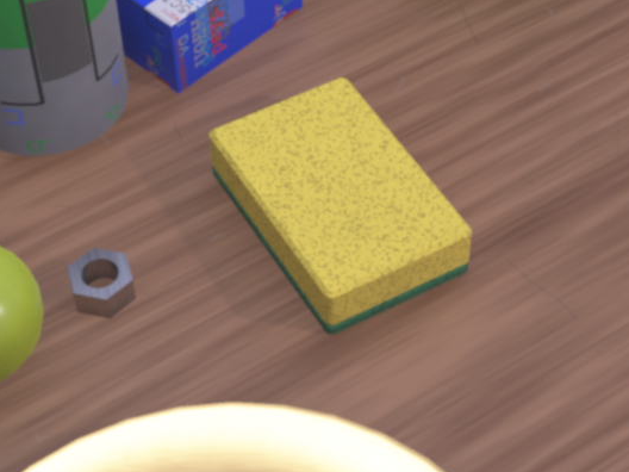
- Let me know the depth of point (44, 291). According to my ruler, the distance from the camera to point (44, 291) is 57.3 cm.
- 57.3 cm
